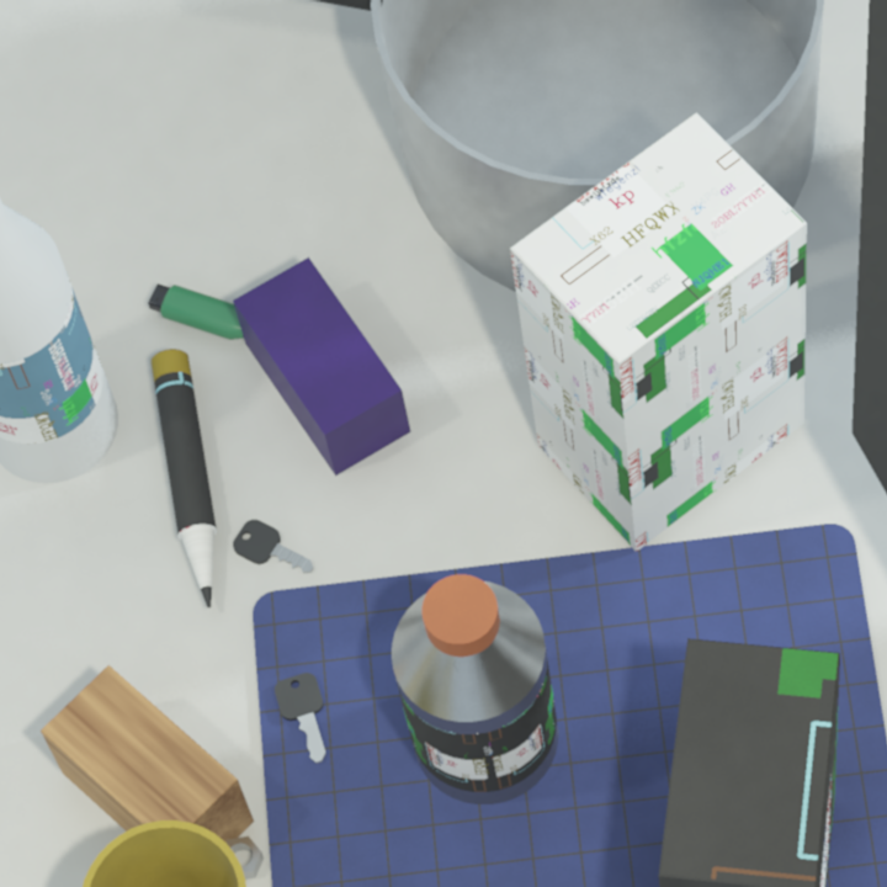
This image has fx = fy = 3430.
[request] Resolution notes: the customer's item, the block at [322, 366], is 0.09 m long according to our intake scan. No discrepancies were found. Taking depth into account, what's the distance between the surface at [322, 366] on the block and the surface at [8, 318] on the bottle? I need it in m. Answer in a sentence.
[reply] I get 0.16 m.
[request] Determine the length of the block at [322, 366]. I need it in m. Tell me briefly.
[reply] 0.09 m.
